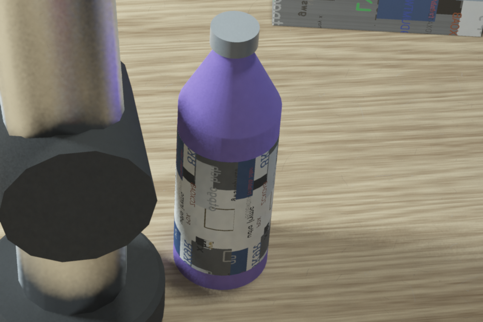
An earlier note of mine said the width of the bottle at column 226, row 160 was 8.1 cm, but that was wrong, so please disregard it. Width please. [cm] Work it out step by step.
Depth ≈ 95.6 cm
Opposite edges: (176, 145), (276, 154)
Apparent span = sqrt((276 - 176)^2 + (154 - 145)^2) = 100 px
Focal length ≈ 1480 px
Real span = depth * apparent span / focal length = 95.6 * 100 / 1480 = 6.5 cm
